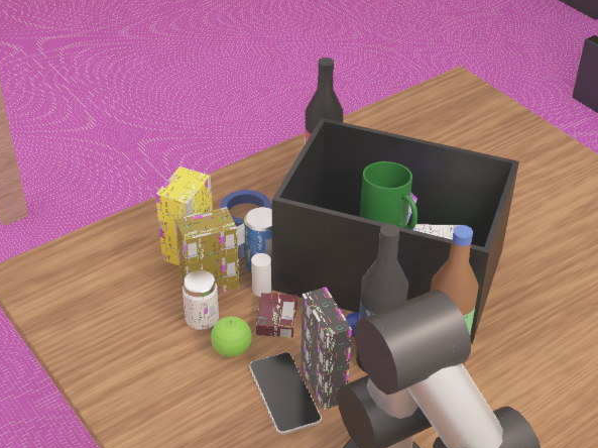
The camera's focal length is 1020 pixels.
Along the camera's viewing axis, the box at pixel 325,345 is 1.59 m out.
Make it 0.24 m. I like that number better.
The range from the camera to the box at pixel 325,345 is 1.59 m.
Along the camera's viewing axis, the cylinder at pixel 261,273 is 1.85 m out.
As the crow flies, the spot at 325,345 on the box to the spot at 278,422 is 0.17 m.
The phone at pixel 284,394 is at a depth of 1.71 m.
